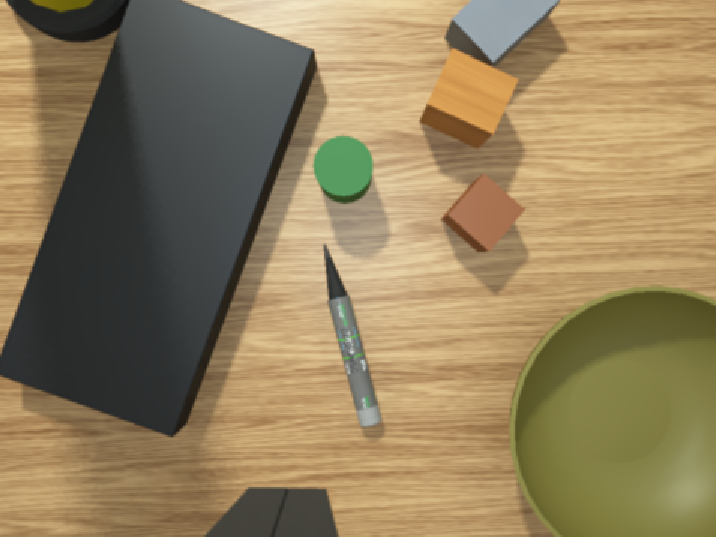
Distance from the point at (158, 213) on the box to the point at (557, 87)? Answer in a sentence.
Between the point at (158, 213) on the box and the point at (557, 87), the distance is 27.7 cm.
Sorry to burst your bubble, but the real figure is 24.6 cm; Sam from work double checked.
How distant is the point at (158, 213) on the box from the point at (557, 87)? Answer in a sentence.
A straight line from the point at (158, 213) on the box to the point at (557, 87) would be 24.6 cm long.
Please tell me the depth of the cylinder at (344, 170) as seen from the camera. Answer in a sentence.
The camera is separated from the cylinder at (344, 170) by 31.6 cm.
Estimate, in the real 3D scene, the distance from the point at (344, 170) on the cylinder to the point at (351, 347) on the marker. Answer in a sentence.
The 3D distance between the point at (344, 170) on the cylinder and the point at (351, 347) on the marker comes to 10.2 cm.
